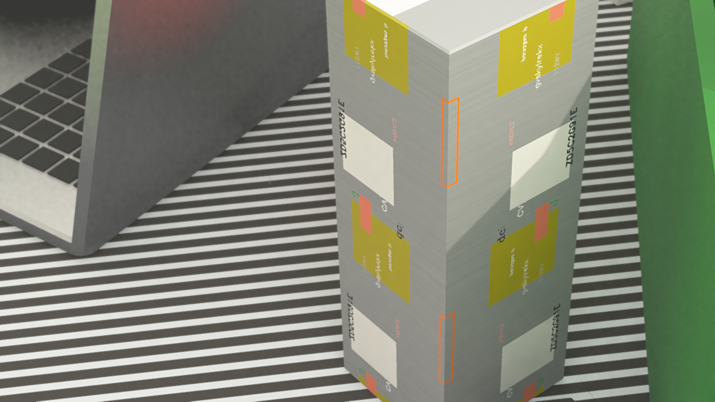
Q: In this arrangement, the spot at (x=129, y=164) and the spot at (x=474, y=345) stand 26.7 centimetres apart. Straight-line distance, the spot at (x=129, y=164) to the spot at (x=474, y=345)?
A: 26.7 centimetres
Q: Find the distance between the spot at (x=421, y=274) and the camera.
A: 66.5 centimetres
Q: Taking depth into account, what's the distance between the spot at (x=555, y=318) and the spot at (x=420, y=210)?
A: 13.4 centimetres
